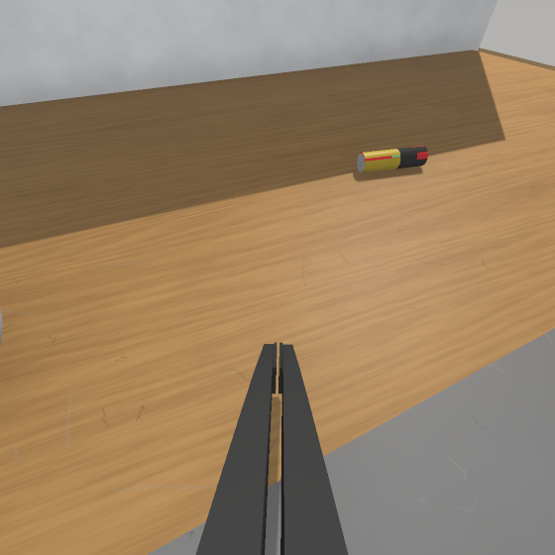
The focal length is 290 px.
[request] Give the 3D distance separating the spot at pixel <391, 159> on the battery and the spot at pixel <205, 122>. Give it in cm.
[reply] 18.8 cm
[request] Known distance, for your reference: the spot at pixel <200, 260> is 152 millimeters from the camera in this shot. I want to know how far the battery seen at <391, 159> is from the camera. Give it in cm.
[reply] 20.1 cm
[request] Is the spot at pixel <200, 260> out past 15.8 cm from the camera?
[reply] No
